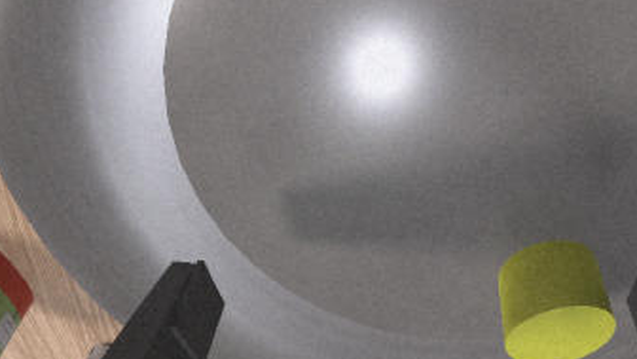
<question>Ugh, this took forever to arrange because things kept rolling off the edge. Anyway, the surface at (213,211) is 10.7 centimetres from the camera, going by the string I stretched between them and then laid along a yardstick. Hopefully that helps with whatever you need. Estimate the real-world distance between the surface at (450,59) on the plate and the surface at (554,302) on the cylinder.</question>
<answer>I get 5.2 centimetres.</answer>
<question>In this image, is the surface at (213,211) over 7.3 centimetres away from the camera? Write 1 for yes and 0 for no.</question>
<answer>1</answer>
